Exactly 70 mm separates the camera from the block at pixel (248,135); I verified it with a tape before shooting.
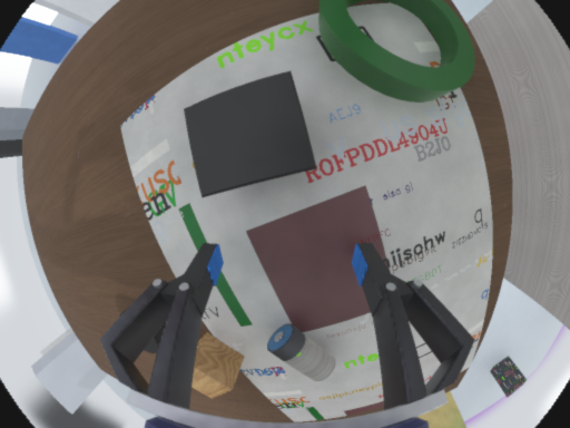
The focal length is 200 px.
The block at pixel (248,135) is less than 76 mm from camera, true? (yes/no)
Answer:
yes
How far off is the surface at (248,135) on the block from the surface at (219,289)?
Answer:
~100 mm
